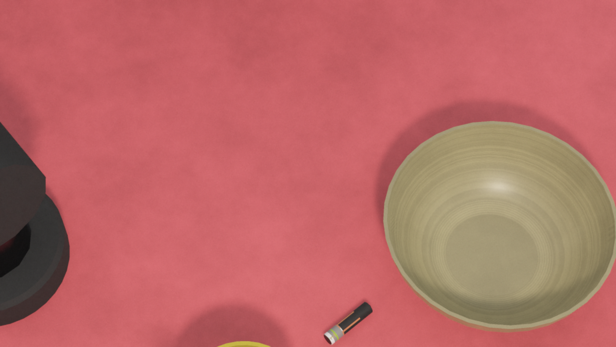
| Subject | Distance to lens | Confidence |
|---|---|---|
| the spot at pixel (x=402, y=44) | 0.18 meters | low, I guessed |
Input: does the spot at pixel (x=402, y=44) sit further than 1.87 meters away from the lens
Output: no
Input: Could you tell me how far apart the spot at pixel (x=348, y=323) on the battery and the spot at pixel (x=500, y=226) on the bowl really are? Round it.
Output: about 0.16 meters
